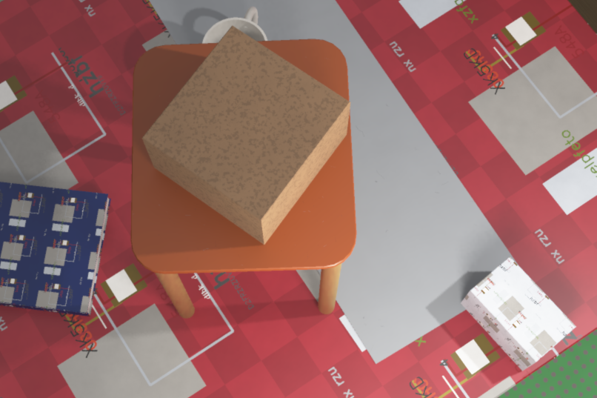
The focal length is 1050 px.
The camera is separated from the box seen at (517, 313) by 1.21 meters.
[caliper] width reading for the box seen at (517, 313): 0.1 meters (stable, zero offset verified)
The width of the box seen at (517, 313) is 0.1 meters.
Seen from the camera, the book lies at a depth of 1.23 meters.
